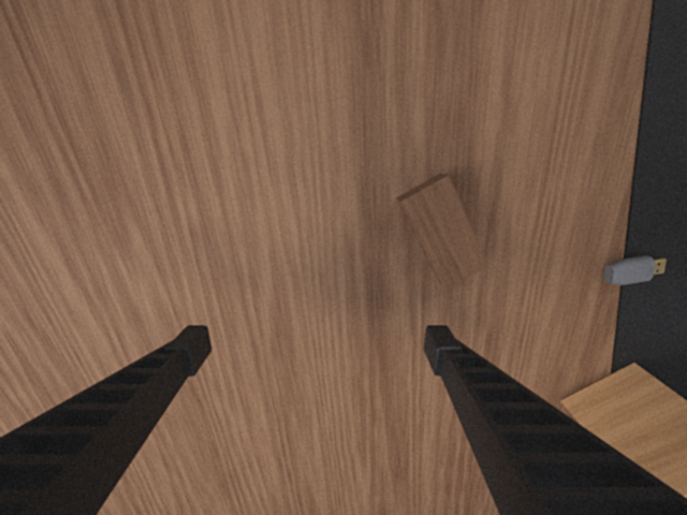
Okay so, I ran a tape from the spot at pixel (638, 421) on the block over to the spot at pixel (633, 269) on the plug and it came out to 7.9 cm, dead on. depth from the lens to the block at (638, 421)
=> 13.8 cm
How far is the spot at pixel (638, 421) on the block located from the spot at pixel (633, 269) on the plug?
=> 7.9 cm
